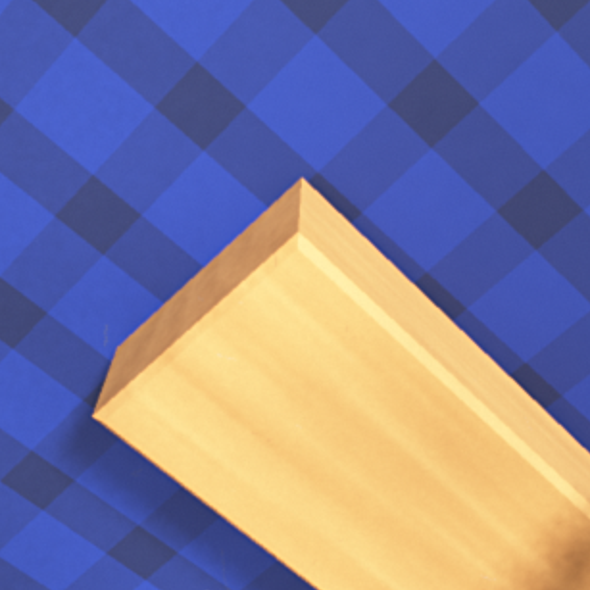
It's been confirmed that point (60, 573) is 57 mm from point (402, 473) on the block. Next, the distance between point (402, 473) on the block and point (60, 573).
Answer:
57 mm
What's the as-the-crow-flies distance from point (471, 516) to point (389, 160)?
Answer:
about 41 mm
